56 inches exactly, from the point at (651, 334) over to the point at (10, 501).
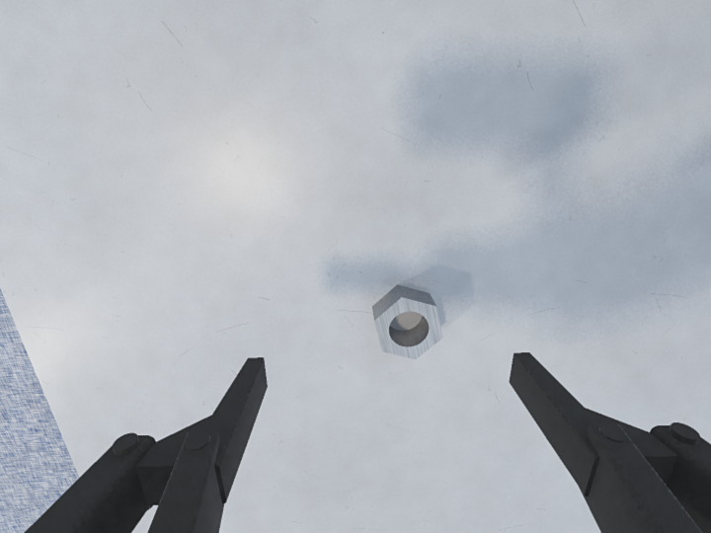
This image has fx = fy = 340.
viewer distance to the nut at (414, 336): 6 inches
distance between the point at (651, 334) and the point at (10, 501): 56 inches
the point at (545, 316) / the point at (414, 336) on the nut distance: 2.5 inches
